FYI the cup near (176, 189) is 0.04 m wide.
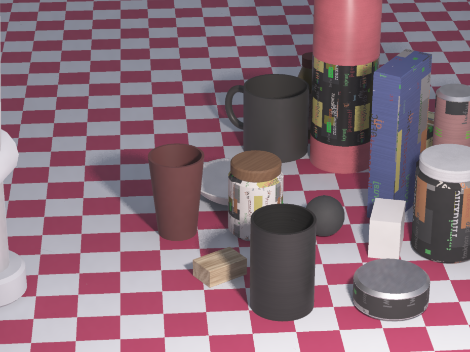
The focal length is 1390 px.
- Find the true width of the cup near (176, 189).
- 0.04 m
